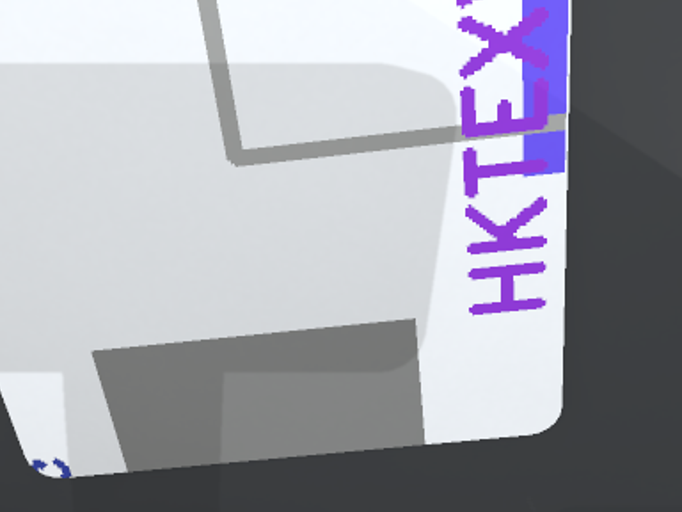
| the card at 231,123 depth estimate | 70mm. |
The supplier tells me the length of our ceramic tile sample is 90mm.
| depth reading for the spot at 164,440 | 86mm. |
